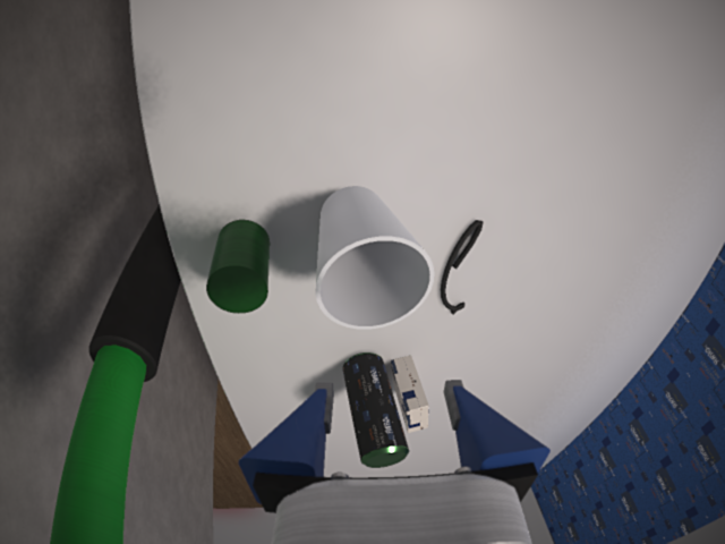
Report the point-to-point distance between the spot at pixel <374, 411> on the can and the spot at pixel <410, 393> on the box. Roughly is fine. Approximately 6 cm.
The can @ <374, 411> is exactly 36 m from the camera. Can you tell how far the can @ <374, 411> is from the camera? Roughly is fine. That 36 m doesn't fit this picture. I'd estimate 36 cm.
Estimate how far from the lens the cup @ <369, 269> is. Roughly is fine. Estimated at 29 cm.
